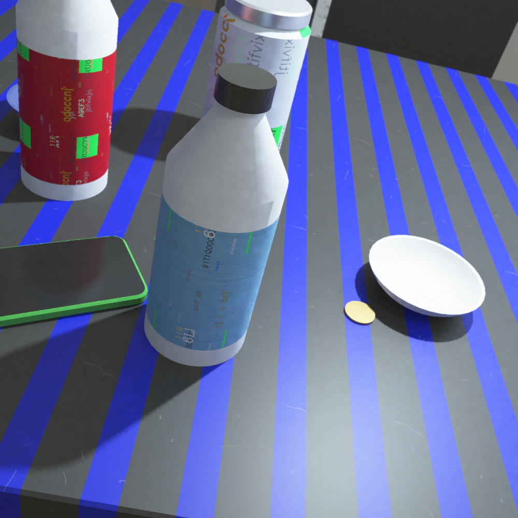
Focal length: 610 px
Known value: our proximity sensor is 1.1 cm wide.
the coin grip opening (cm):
2.3
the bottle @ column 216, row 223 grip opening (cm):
6.5
